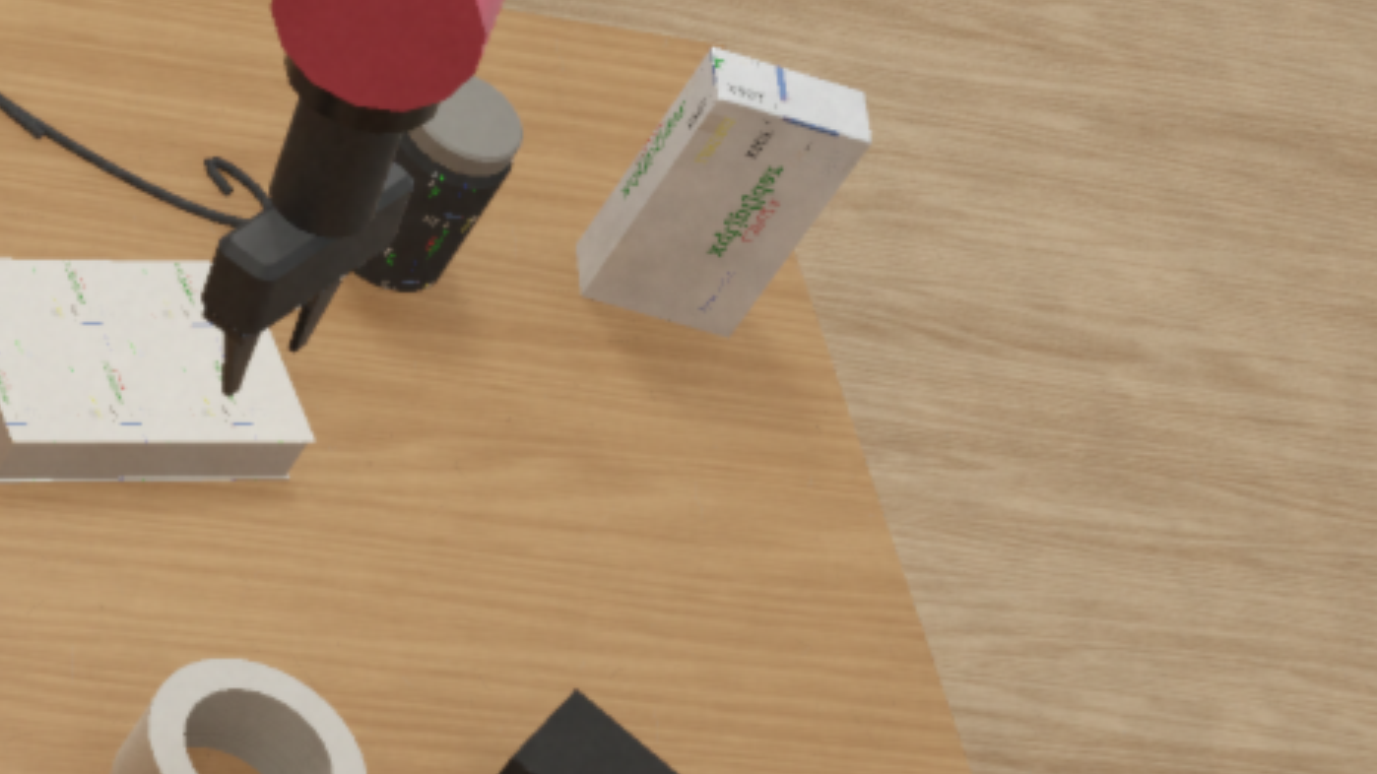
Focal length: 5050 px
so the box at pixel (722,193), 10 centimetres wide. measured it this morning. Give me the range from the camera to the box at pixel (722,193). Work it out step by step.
Physical span: about 10.0 cm (your figure)
Opposite edges: (649, 143), (795, 244)
Apparent span = sqrt((795 - 649)^2 + (244 - 143)^2) = 178 px
Depth = focal length * physical span / apparent span = 5050 * 10.0 / 178 = 283.7 cm
